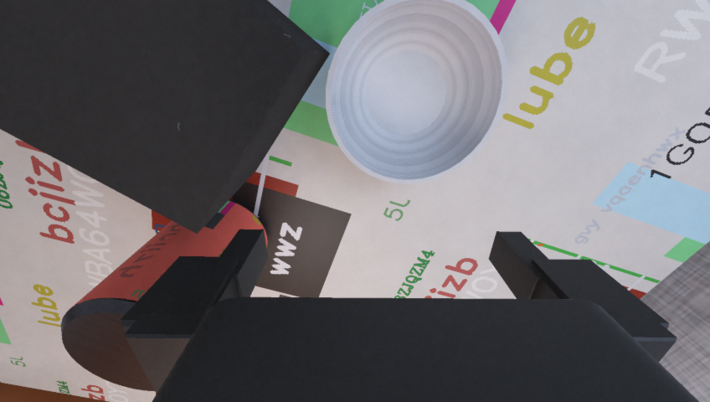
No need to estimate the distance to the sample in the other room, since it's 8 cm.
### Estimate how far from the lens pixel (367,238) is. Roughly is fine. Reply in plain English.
Around 23 cm.

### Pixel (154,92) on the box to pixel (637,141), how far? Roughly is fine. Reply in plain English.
29 cm or so.

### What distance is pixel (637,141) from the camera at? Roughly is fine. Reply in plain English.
Estimated at 19 cm.

